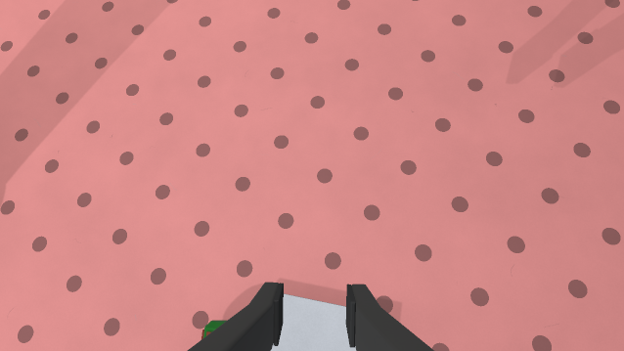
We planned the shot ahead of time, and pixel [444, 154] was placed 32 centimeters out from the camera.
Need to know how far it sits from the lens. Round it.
Depth: 32 centimeters.
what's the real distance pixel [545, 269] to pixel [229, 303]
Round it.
26 centimeters
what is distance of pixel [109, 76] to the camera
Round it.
It's 37 centimeters away.
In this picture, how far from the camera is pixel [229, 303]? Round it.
That's 30 centimeters.
